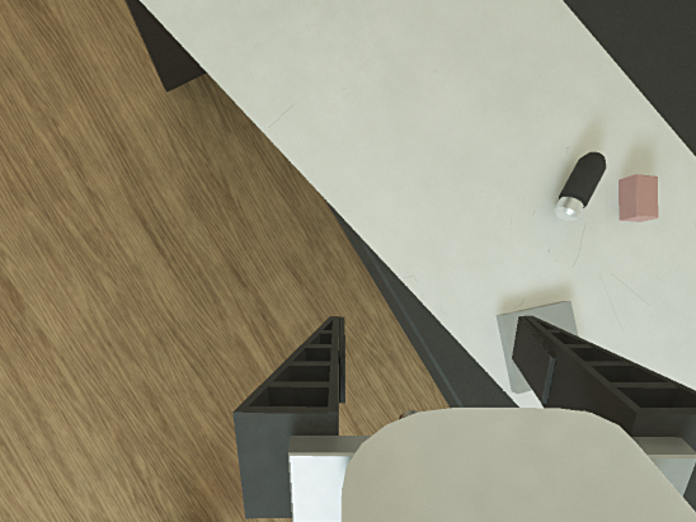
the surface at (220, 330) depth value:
101.6 centimetres
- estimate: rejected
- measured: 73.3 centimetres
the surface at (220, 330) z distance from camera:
73.3 centimetres
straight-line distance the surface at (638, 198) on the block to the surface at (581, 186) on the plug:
3.5 centimetres
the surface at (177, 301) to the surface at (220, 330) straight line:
8.7 centimetres
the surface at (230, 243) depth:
74.9 centimetres
